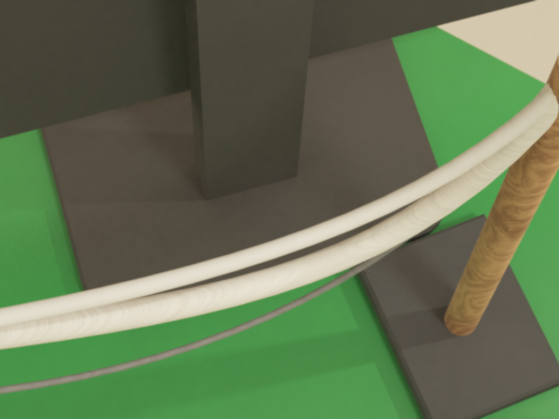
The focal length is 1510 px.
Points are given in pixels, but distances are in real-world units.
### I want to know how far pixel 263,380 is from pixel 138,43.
222 millimetres

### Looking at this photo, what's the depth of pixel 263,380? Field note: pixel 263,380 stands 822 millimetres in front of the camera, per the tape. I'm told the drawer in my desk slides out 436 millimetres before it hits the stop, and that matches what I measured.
822 millimetres

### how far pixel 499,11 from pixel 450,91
1030 millimetres

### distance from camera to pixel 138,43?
708 millimetres

